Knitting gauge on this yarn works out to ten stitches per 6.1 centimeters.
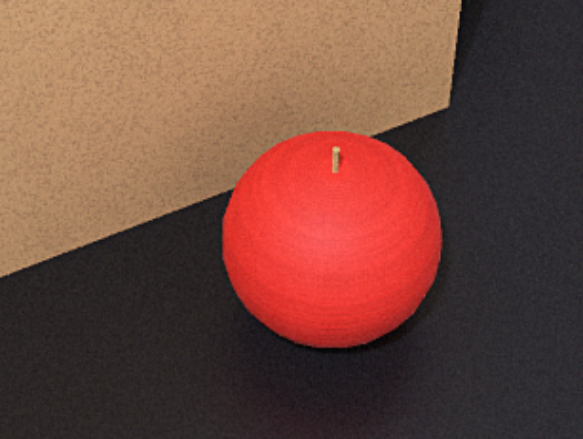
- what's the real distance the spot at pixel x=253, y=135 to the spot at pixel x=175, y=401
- 11.2 centimeters.
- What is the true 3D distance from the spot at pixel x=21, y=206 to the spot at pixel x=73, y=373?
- 6.3 centimeters.
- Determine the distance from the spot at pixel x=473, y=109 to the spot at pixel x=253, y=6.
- 13.3 centimeters.
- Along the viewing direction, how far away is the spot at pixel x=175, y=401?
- 61.6 centimeters.
